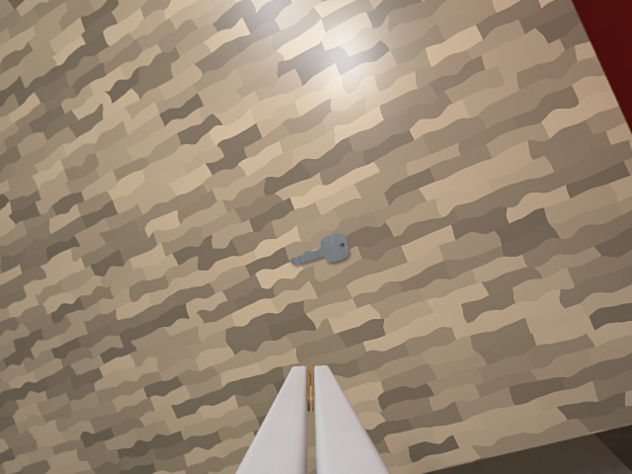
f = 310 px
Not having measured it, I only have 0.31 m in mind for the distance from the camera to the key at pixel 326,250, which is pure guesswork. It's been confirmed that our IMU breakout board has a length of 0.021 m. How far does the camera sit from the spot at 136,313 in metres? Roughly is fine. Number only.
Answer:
0.32
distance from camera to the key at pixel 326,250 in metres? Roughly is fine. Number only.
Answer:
0.27
